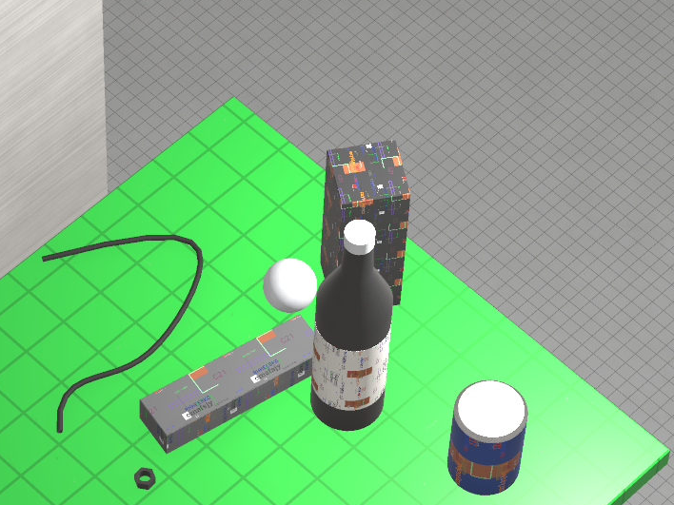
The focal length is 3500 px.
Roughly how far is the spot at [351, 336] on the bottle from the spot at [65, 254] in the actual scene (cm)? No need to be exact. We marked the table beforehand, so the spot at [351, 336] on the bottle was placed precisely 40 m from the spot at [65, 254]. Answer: I think there's been a mix-up: it looks like 40 cm, not 40 m.
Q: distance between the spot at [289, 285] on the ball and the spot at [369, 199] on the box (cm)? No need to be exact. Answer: 17 cm
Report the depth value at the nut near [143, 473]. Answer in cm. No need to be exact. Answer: 353 cm
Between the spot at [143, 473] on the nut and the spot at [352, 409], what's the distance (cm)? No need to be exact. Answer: 22 cm
